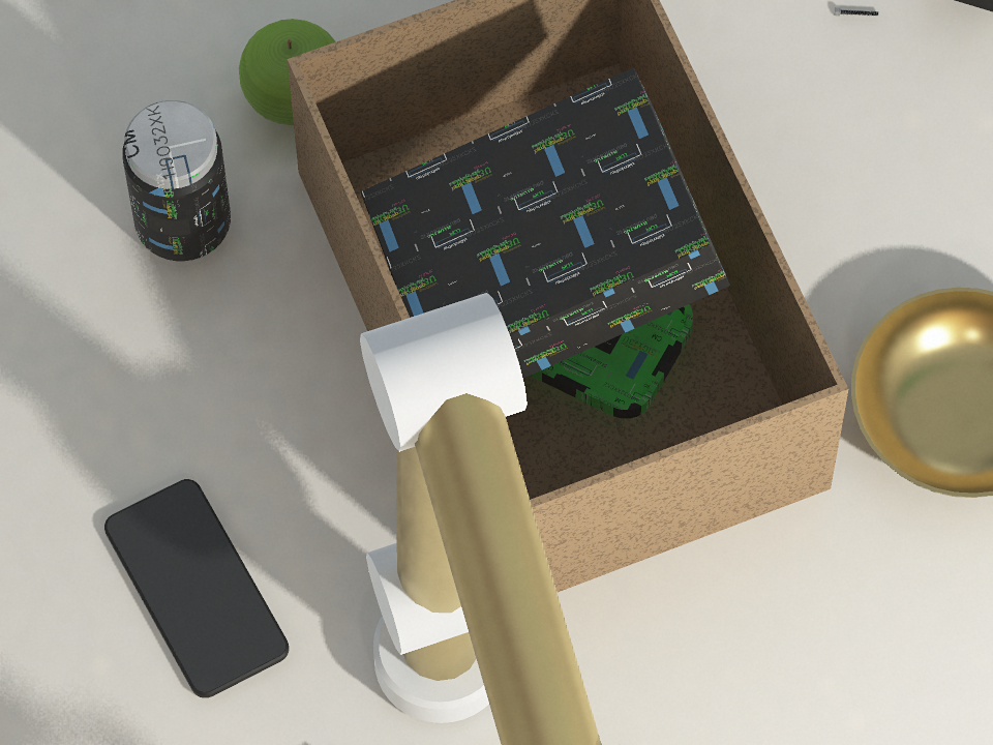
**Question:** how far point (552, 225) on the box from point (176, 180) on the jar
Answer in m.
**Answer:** 0.28 m

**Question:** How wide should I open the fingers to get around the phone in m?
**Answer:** 0.07 m

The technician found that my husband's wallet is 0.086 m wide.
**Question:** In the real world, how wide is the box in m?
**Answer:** 0.21 m

